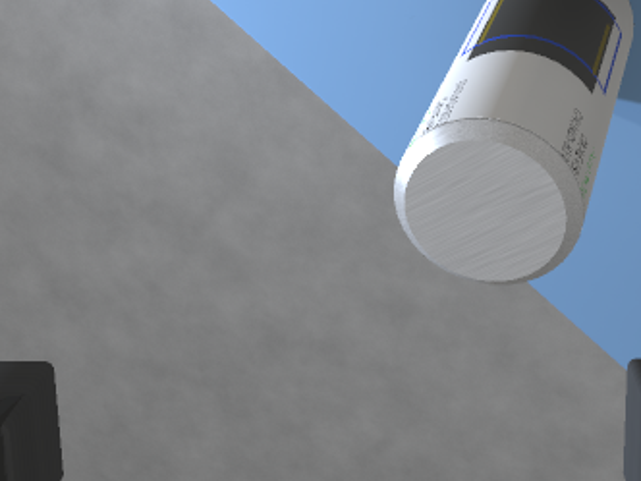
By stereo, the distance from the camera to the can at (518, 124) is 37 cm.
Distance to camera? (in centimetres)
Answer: 37
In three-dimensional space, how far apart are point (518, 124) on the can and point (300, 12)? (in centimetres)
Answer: 19.4
